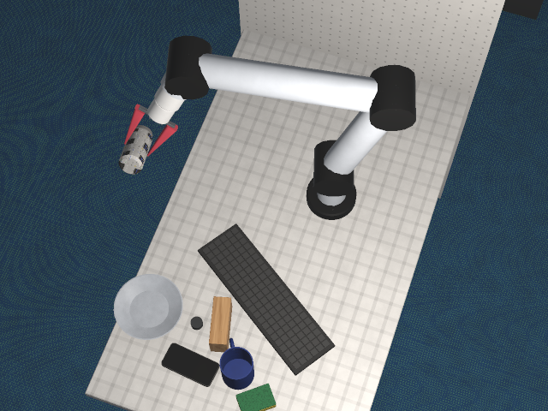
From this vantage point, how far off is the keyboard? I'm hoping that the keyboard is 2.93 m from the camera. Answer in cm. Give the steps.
Physical size ≈ 12.8 cm
Edge pixels: (247, 313), (284, 283)
Size in the image = sqrt((284 - 247)^2 + (313 - 283)^2) = 48 px
Focal length ≈ 1030 px
Depth = focal length * physical size / size in the image = 1030 * 12.8 / 48 = 274.7 cm
